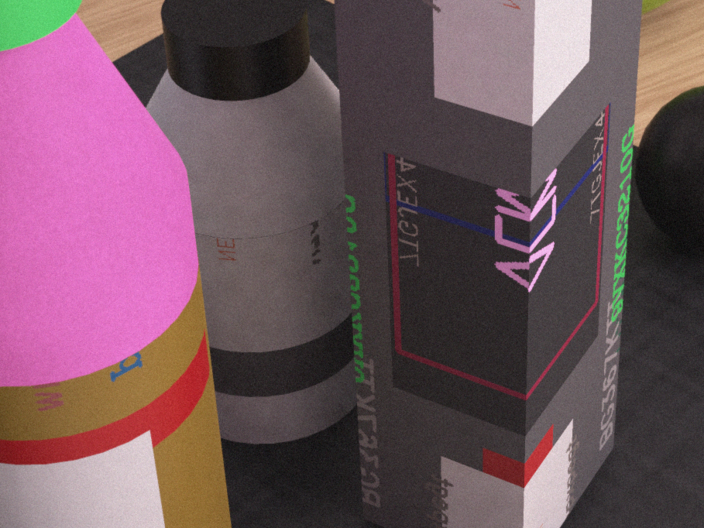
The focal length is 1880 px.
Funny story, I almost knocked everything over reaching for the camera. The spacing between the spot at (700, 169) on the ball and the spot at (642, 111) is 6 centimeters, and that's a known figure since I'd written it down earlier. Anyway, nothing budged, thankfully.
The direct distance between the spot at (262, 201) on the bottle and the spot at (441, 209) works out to 4 centimeters.
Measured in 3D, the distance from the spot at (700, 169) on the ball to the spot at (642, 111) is 6 centimeters.
